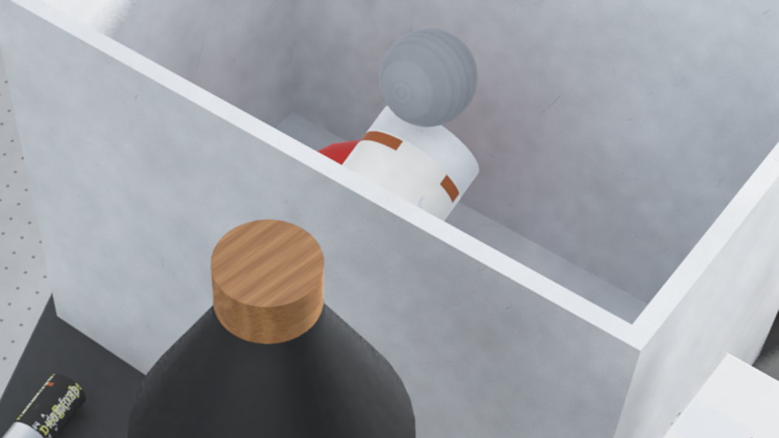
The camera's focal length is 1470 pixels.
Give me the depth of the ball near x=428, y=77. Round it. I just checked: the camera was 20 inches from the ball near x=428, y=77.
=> You said it's 20 inches.
